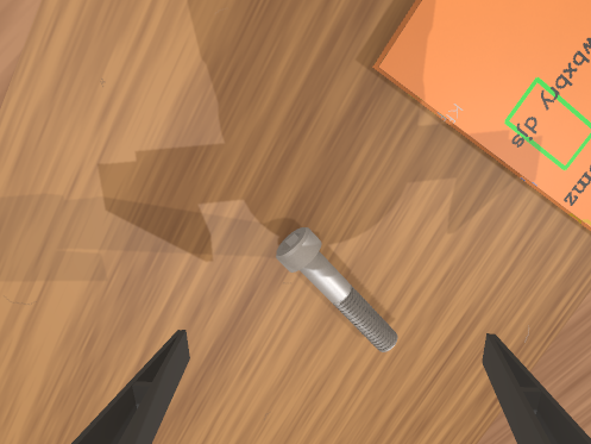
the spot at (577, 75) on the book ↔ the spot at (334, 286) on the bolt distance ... 13.3 centimeters
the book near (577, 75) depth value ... 17.2 centimeters
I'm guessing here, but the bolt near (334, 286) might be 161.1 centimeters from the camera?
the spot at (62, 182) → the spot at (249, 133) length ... 7.4 centimeters
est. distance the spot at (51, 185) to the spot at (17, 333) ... 6.9 centimeters
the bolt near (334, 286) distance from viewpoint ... 18.6 centimeters
